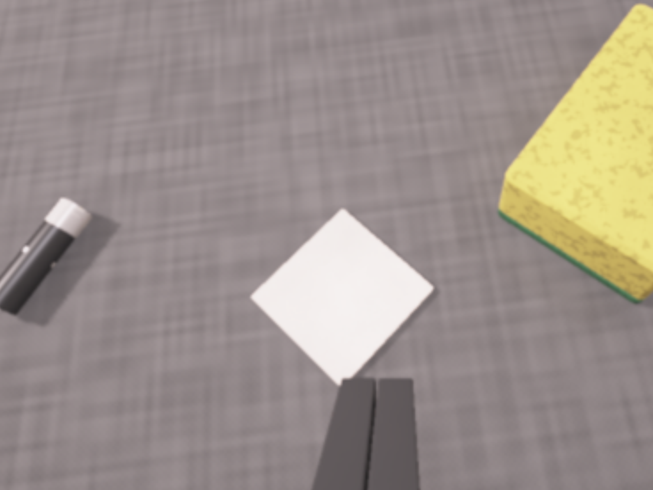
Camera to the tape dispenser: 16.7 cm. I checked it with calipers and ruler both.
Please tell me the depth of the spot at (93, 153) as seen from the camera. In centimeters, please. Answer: 30.4
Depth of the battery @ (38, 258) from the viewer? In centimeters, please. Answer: 27.3
